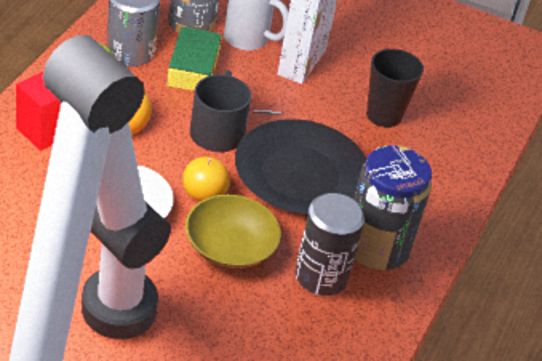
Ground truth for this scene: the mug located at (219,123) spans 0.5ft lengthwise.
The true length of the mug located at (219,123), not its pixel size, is 0.5ft.
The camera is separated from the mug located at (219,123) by 7.6ft.
